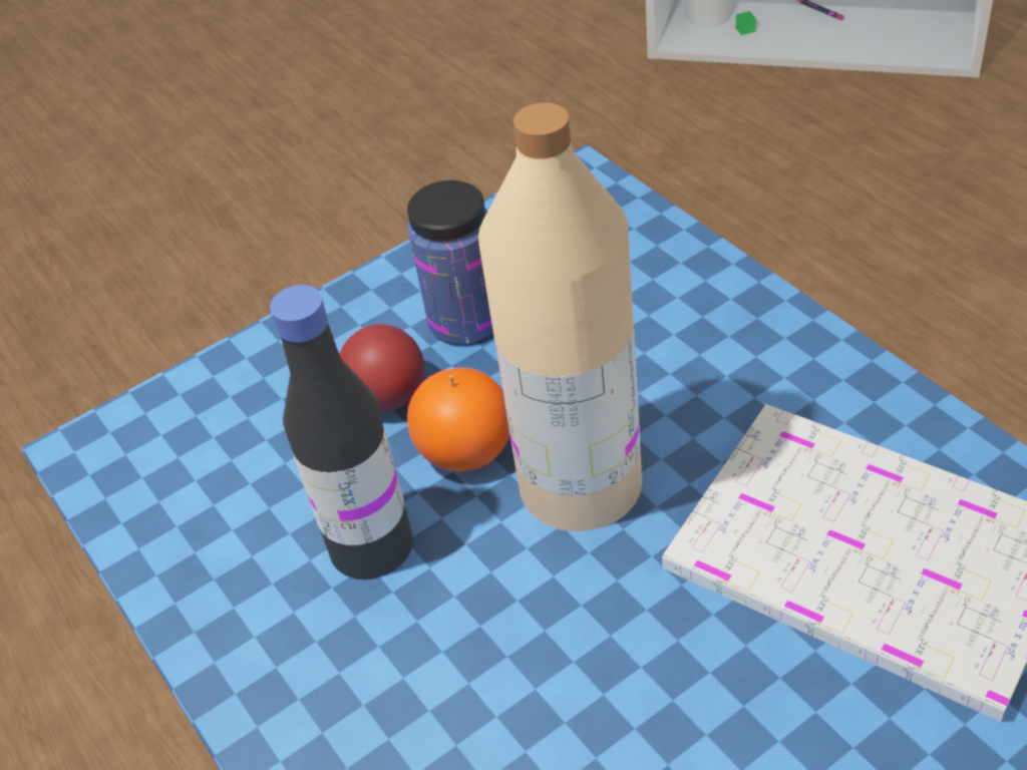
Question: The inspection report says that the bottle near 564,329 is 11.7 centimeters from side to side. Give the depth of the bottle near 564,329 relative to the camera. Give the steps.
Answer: Real span = 11.7 cm (your figure)
Edges: (493, 328), (632, 305)
Span in pixels = sqrt((632 - 493)**2 + (328 - 305)**2) = 141 px
Focal length ~ 1280 px
Distance = focal length * real span / span in pixels = 1280 * 11.7 / 141 = 106.2 cm
